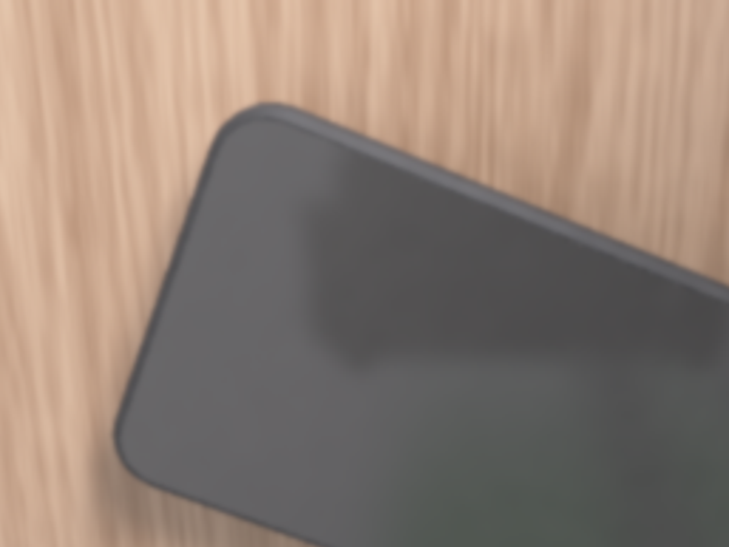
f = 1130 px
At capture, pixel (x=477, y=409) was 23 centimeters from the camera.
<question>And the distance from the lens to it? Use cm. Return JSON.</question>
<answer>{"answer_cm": 23}</answer>
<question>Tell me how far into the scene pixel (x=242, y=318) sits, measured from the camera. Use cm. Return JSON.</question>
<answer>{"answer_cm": 23}</answer>
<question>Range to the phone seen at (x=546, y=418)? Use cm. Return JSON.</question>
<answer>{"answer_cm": 22.9}</answer>
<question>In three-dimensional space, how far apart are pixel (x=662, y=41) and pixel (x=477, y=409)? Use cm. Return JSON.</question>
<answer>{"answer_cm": 8.2}</answer>
